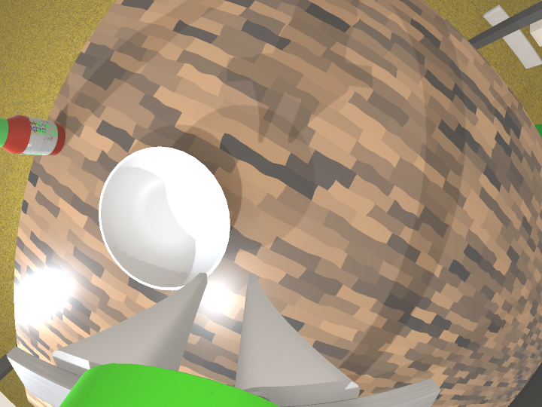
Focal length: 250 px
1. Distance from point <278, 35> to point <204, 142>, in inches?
roughly 5.7in
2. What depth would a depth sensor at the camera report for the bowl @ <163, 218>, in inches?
roughly 9.8in
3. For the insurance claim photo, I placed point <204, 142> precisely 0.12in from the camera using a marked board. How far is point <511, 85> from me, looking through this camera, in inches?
roughly 45in
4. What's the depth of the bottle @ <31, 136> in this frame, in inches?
roughly 6.8in
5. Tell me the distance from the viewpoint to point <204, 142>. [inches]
It looks closer to 9.6in, so I'd double-check that 0.12in.
